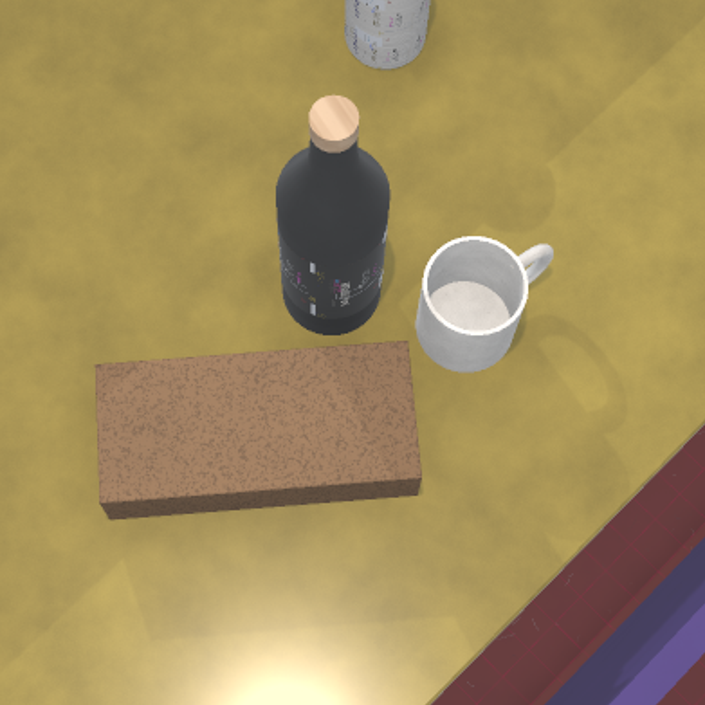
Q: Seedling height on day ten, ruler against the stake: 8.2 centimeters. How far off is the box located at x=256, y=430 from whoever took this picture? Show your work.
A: Physical size: about 11.0 cm
Endpoints: (250, 354), (262, 507)
Size in the image = sqrt((262 - 250)^2 + (507 - 354)^2) = 153 px
Focal length: about 1600 px
Distance from the camera = focal length * physical size / size in the image = 1600 * 11.0 / 153 = 115.0 cm
